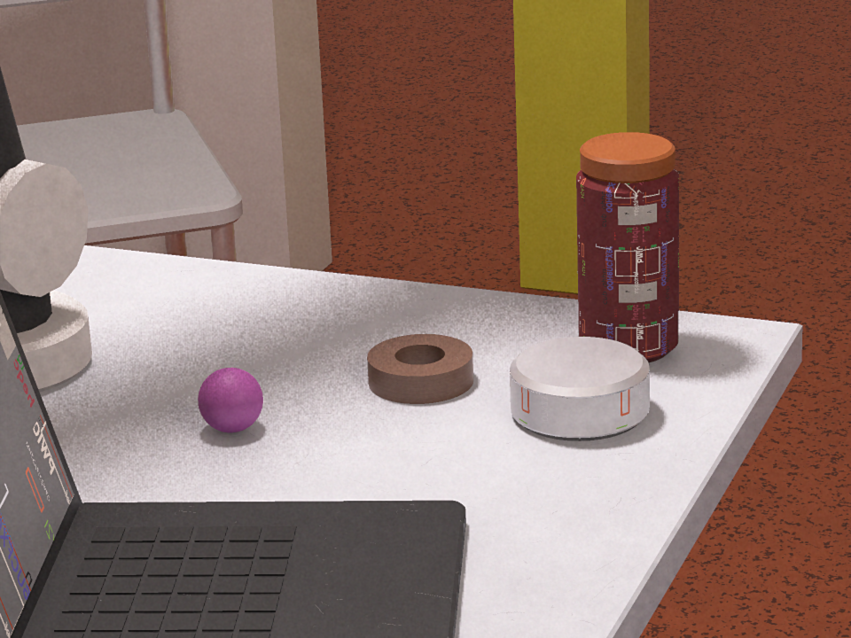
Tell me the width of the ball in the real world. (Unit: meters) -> Approx. 0.04 m.
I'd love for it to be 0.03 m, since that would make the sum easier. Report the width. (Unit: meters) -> Approx. 0.04 m.
